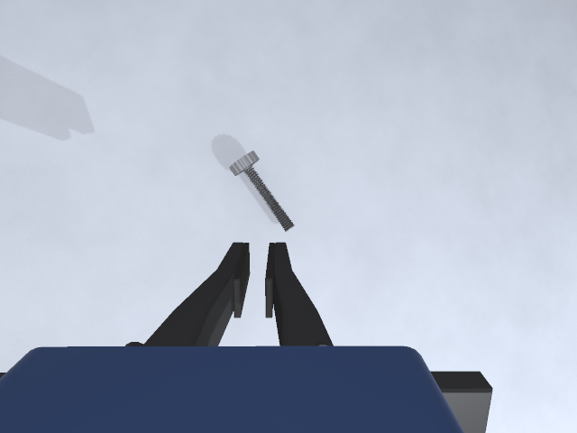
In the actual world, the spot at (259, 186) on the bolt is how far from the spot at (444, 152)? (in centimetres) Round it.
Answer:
17
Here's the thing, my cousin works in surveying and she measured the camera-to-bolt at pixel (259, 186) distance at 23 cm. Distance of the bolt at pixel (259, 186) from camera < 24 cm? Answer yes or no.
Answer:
Yes
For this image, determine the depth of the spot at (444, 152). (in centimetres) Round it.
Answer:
30
